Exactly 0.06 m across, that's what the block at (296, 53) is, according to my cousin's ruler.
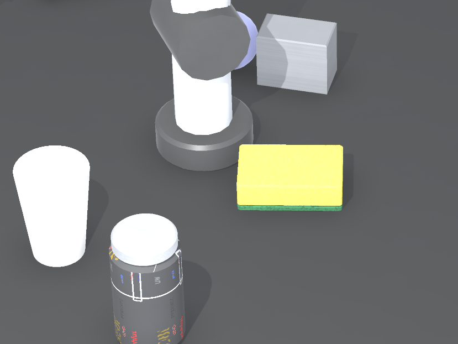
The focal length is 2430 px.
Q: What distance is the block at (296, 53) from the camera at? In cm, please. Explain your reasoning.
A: Actual size ≈ 6.0 cm (from the question)
Opposite edges: (256, 48), (336, 59)
Apparent size = √((336 − 256)² + (59 − 48)²) = 81 px
Distance from the camera = focal length × actual size / apparent size = 2430 × 6.0 / 81 = 180.0 cm
